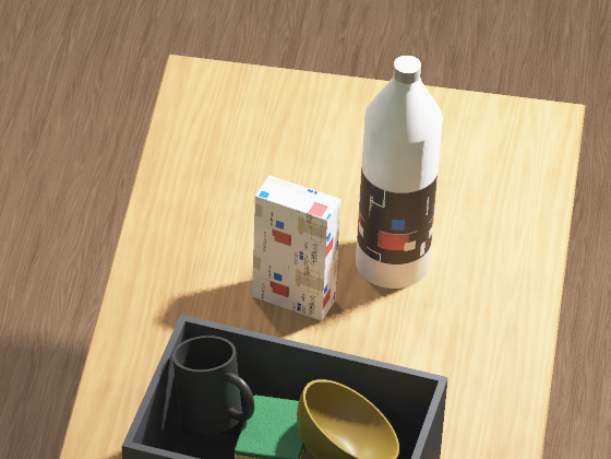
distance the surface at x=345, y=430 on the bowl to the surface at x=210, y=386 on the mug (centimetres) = 16
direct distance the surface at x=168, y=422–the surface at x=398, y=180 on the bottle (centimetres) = 39
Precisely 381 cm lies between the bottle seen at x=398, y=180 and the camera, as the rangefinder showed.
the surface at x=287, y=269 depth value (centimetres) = 386
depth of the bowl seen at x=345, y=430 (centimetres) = 359
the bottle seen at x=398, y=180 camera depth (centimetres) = 381
